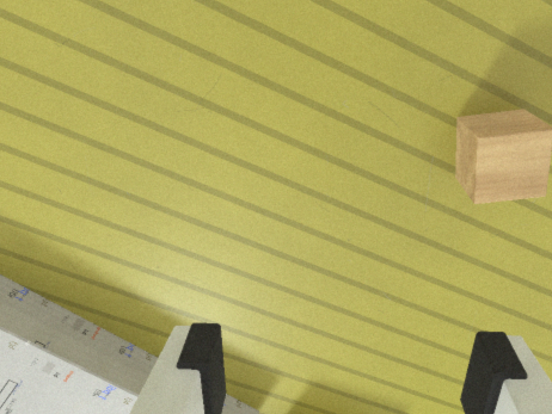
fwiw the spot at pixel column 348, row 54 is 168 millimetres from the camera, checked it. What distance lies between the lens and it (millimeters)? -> 168 millimetres.
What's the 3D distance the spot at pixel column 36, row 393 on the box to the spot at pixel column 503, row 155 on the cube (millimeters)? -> 225 millimetres.
